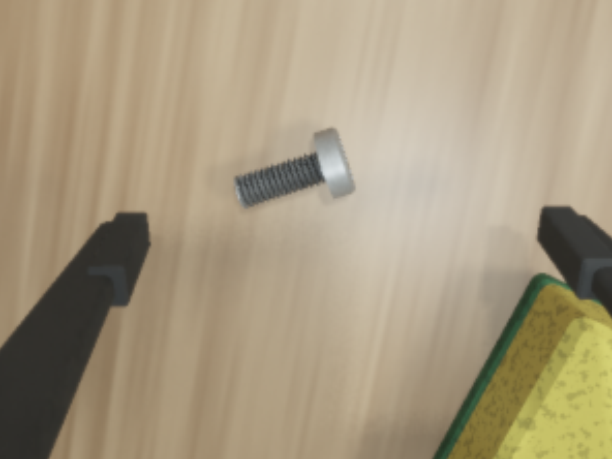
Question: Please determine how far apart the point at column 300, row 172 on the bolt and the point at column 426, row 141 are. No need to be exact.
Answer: I get 0.03 metres.

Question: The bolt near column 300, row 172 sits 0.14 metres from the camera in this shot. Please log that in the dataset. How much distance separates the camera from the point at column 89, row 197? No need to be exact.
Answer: The depth is 0.15 metres.

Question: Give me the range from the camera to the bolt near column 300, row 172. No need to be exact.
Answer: Based on your figure, 0.14 metres.

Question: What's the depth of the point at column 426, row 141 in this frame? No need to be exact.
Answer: 0.15 metres from the camera.

